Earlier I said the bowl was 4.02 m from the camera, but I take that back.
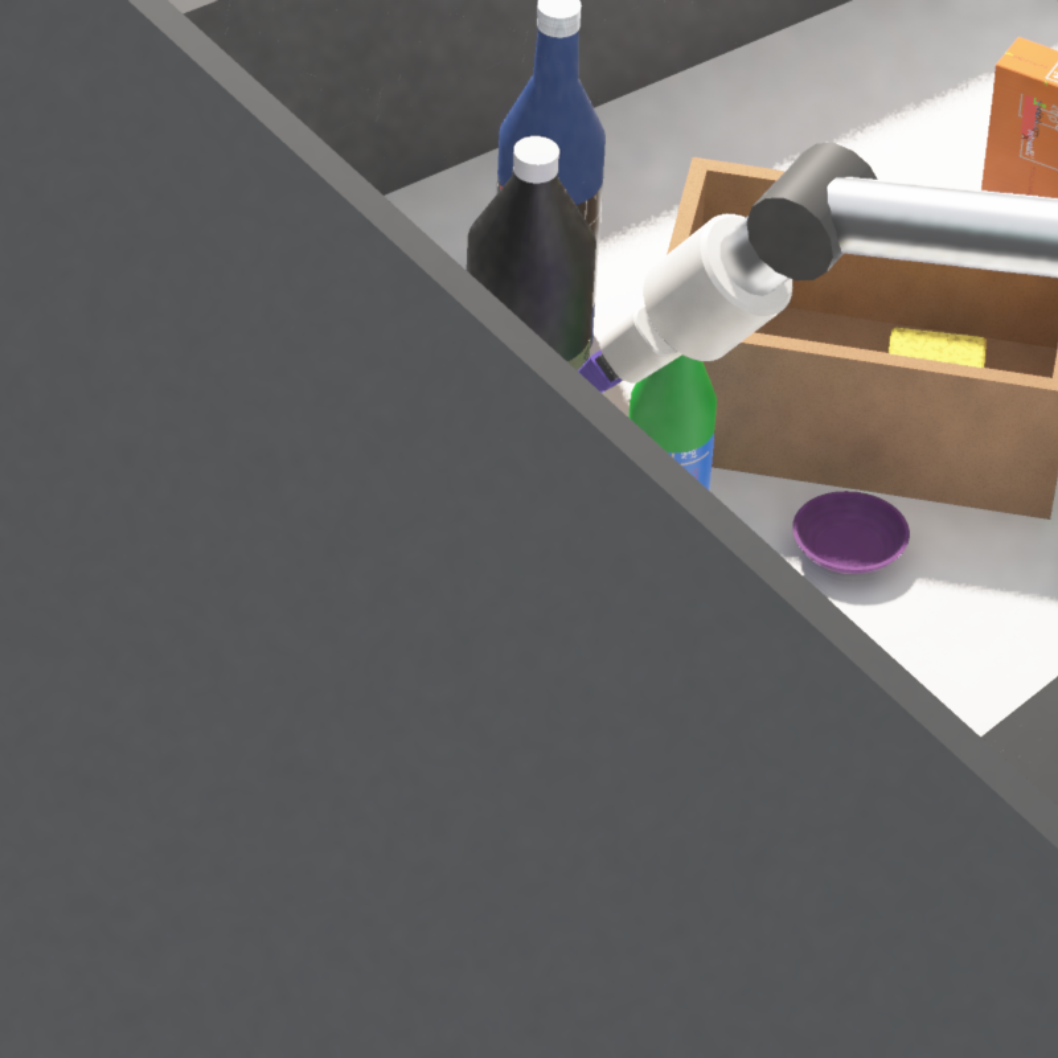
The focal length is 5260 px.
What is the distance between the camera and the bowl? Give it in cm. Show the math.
Actual span ~ 8.1 cm
Edges: (794, 532), (909, 532)
Apparent span = 909 - 794 = 115 px
Distance = focal length * actual span / apparent span = 5260 * 8.1 / 115 = 370.5 cm
